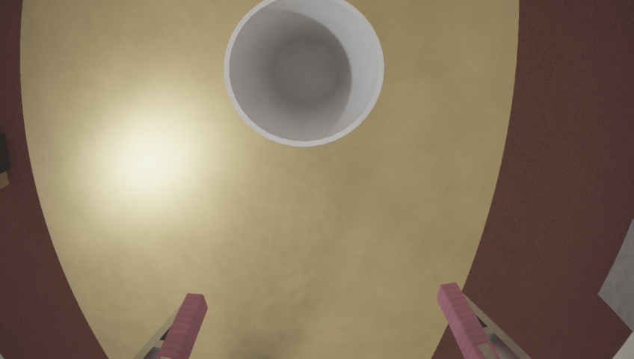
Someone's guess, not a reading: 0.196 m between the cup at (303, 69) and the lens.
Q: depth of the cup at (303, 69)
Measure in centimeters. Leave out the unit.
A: 25
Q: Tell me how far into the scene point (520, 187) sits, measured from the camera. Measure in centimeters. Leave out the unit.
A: 115.7
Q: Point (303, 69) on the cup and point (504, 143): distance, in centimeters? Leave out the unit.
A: 22.7
